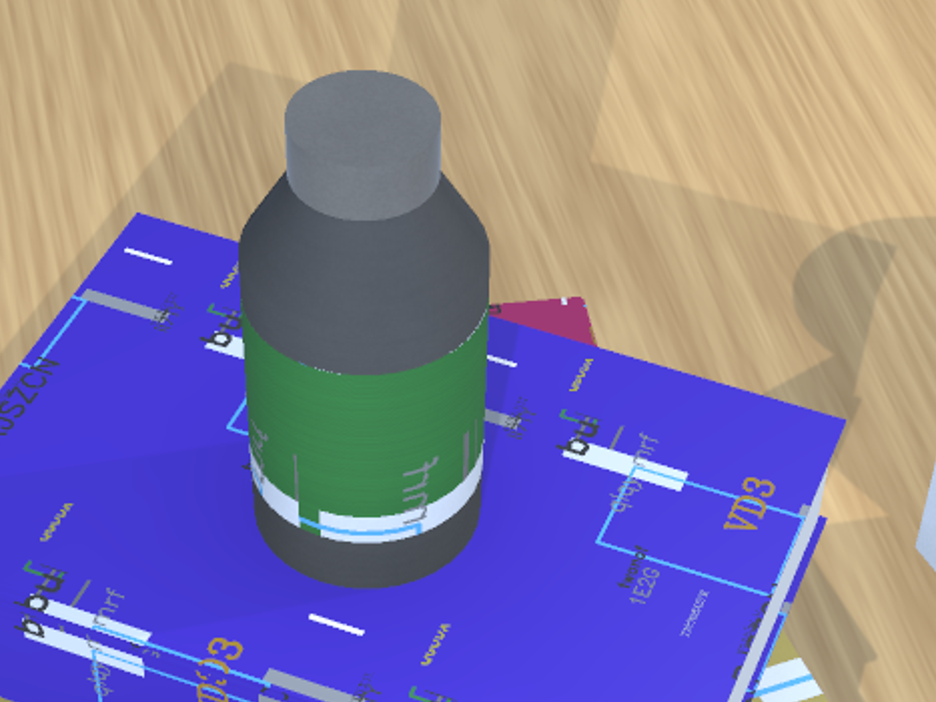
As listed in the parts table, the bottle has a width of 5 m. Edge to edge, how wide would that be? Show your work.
5 m can't be right, so I'll go by the picture.
Depth ≈ 49.0 cm
Opposite edges: (243, 329), (486, 329)
Span in the image = 486 − 243 = 243 px
Focal length ≈ 2420 px
Real span = depth × span in the image ÷ focal length = 49.0 × 243 ÷ 2420 = 4.9 cm
